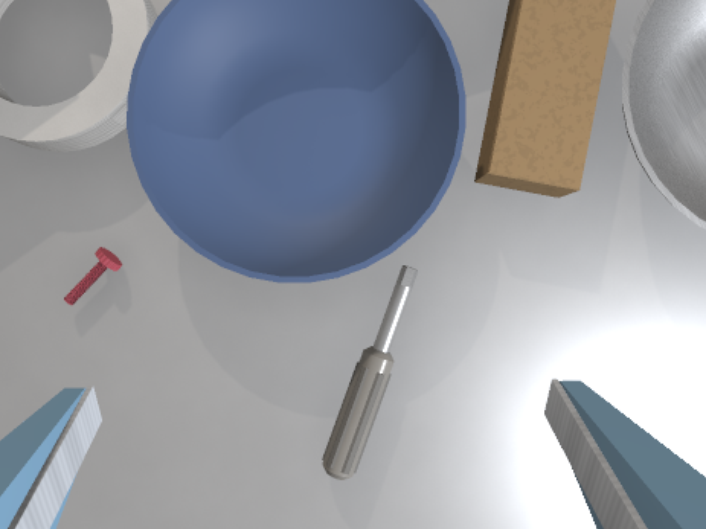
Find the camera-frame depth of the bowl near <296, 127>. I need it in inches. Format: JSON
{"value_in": 11.4}
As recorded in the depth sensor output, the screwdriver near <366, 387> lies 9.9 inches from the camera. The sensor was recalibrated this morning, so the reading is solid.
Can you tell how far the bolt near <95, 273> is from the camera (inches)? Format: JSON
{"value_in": 10.1}
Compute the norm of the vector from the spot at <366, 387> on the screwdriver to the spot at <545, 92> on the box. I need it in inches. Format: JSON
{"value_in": 6}
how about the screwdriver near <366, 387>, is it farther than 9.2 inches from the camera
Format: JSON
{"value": true}
